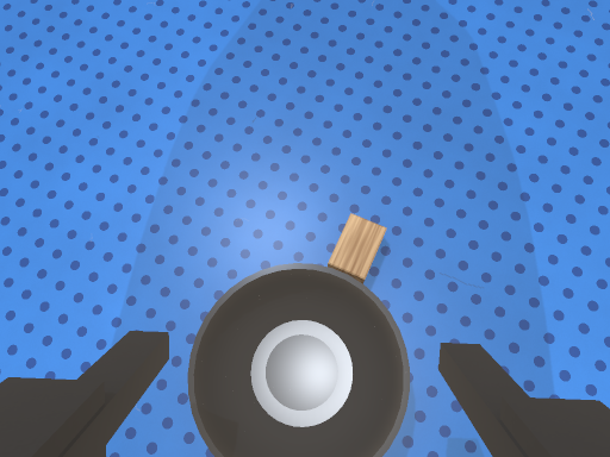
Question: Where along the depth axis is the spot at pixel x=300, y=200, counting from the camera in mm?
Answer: 287 mm

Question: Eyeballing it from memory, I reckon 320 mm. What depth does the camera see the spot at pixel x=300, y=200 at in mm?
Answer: 287 mm

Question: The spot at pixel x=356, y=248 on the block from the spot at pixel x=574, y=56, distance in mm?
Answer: 209 mm

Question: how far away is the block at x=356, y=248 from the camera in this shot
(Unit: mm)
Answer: 257 mm

